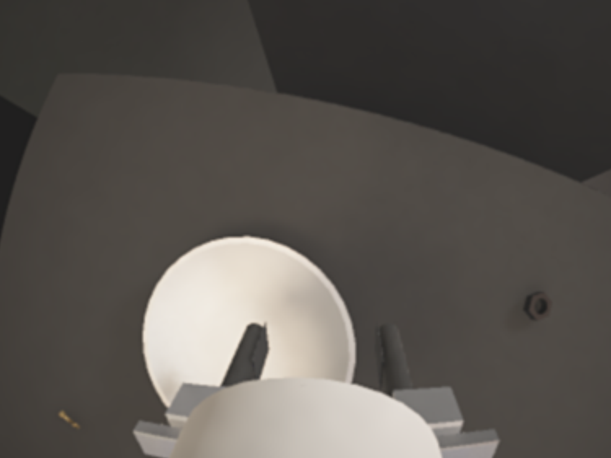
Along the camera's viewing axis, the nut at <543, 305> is 18.2 centimetres out.
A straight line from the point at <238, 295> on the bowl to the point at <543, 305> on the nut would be 18.9 centimetres long.
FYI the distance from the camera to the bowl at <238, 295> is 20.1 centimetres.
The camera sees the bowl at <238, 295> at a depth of 20.1 centimetres.
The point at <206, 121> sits 22.4 centimetres from the camera.
